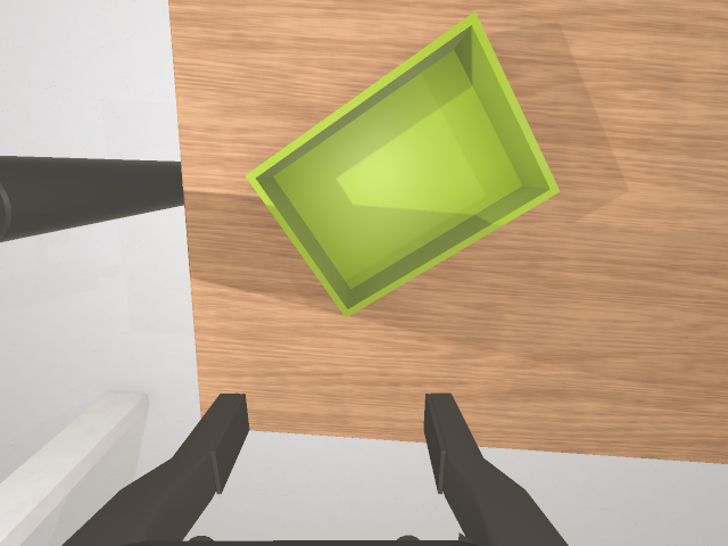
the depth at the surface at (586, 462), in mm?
~1550 millimetres
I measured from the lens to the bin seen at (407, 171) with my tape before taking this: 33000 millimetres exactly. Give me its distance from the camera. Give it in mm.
About 344 millimetres, going by the photo. Is 33000 millimetres a typo?
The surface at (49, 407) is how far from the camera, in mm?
~1516 millimetres
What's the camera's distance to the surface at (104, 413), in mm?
~1353 millimetres
